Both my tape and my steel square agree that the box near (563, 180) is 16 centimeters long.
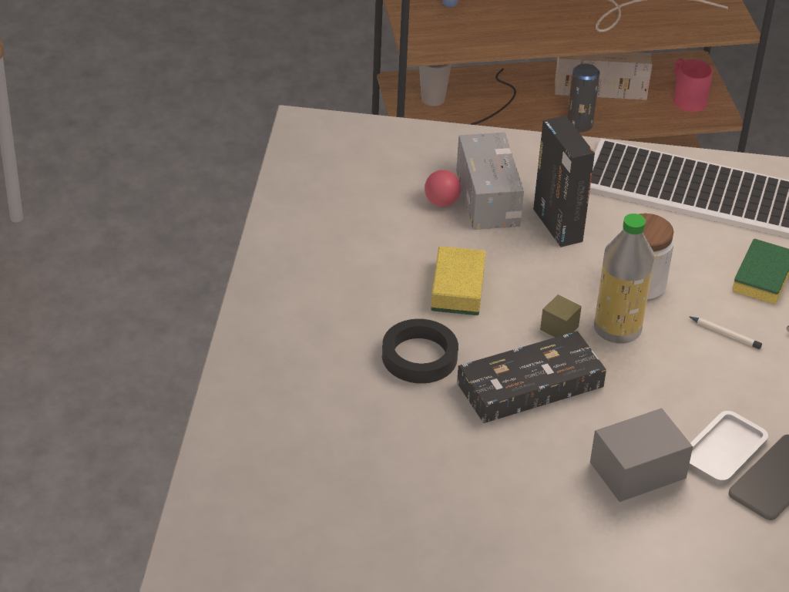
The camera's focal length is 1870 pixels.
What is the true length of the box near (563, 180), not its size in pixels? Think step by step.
Physical span = 16.0 cm (given)
So the length is 16.0 cm.
